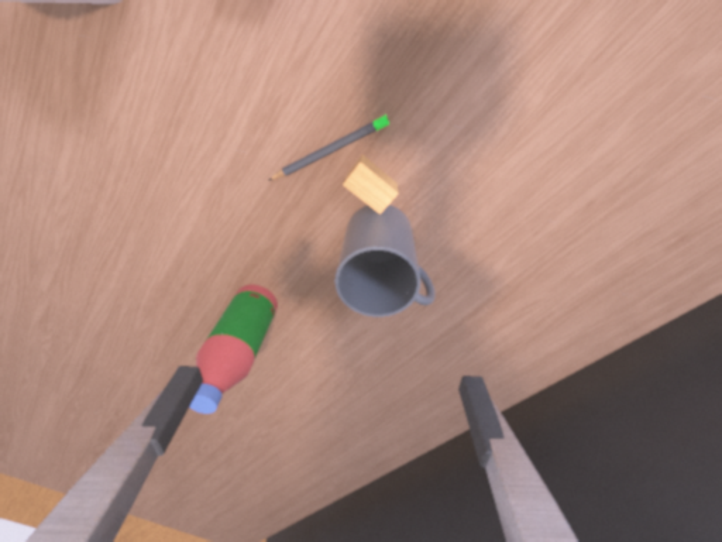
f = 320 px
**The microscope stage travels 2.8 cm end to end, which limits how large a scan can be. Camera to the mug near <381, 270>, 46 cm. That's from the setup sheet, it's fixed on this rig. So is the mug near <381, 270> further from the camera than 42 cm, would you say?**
Yes

